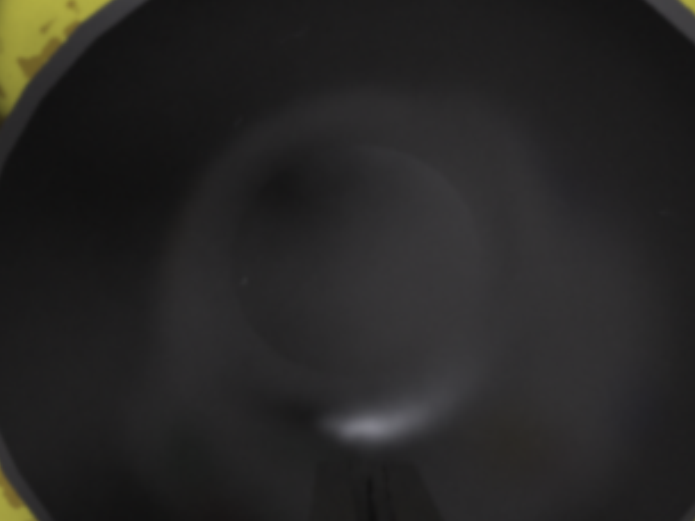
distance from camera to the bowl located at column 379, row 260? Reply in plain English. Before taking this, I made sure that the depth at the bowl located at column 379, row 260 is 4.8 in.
The camera is 4.8 in from the bowl located at column 379, row 260.
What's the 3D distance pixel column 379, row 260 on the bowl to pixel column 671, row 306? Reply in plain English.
I get 1.8 in.
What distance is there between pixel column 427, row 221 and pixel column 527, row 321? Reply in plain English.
I get 1 in.
